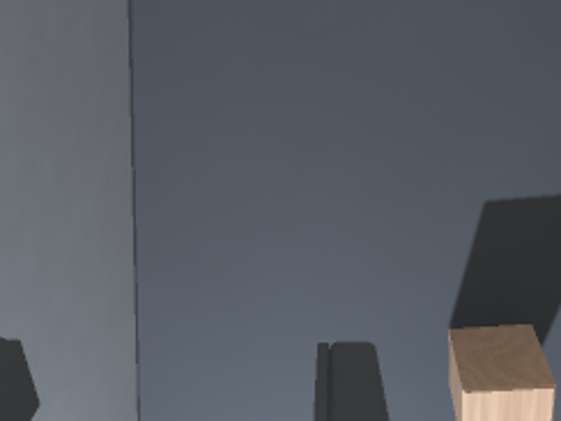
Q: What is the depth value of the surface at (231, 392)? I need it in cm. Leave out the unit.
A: 29.5
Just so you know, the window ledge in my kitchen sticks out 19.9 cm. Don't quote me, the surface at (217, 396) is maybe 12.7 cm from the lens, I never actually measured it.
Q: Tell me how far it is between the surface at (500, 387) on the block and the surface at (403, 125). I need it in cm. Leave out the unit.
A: 10.9
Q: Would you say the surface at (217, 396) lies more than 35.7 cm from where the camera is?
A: No
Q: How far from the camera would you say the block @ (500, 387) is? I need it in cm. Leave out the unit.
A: 23
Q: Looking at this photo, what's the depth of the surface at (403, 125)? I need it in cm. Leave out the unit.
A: 21.5
